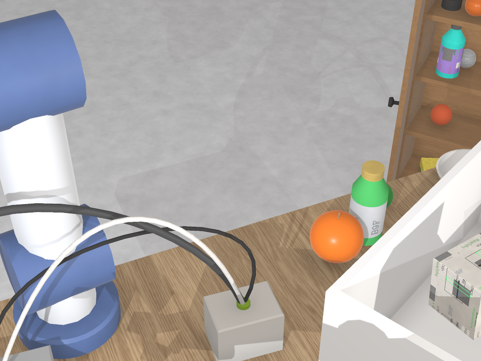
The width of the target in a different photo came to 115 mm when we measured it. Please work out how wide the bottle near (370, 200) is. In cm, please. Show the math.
Depth ≈ 102.2 cm
Endpoints: (350, 200), (386, 205)
Size in pixels = √((386 - 350)² + (205 - 200)²) = 36 px
Focal length ≈ 750 px
Physical size = depth × size in pixels / focal length = 102.2 × 36 / 750 = 4.9 cm
